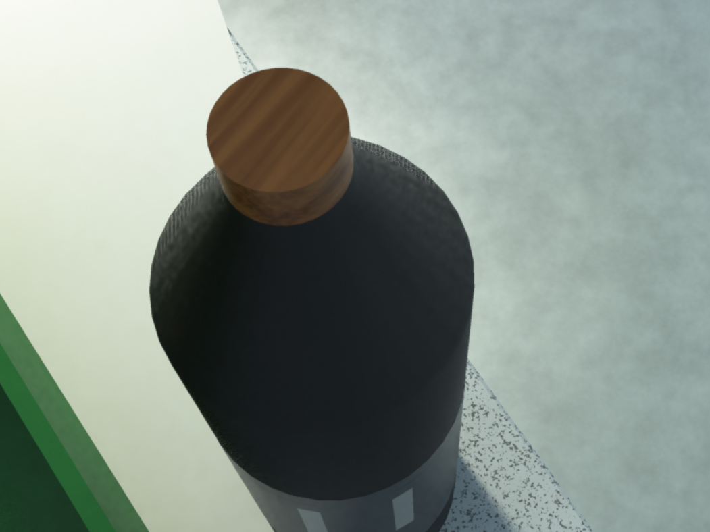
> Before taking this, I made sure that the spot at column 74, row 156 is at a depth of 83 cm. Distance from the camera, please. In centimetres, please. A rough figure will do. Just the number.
83
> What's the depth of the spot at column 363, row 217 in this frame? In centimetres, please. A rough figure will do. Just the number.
37
